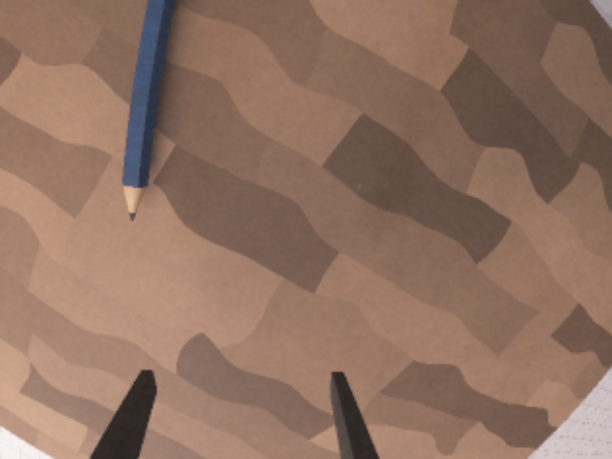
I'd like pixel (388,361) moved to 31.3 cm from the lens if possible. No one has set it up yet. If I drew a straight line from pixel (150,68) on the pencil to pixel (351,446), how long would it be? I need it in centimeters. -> 13 cm.
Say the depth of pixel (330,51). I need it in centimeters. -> 13.1 cm.
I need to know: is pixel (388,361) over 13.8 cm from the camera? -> Yes.
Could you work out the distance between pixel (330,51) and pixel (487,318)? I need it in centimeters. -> 13.5 cm.
